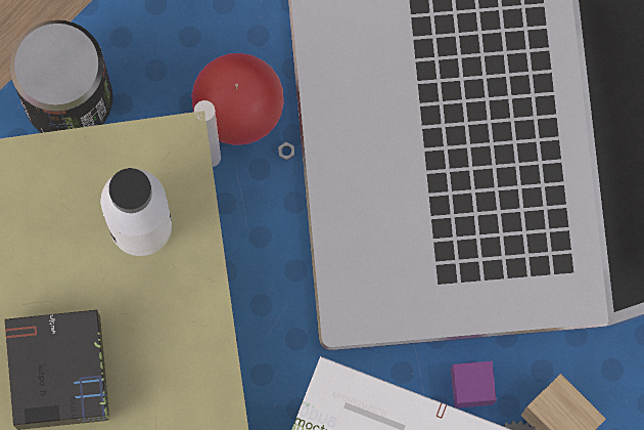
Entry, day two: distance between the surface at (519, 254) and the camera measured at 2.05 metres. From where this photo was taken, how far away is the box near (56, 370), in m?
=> 1.85 metres
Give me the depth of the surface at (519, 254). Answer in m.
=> 2.05 metres
